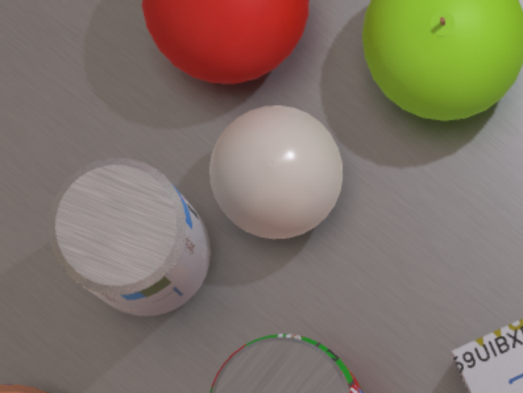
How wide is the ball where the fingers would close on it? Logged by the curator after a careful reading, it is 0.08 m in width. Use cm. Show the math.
Actual span = 8.0 cm (from the question)
No estimate is needed, so the answer is 8.0 cm.
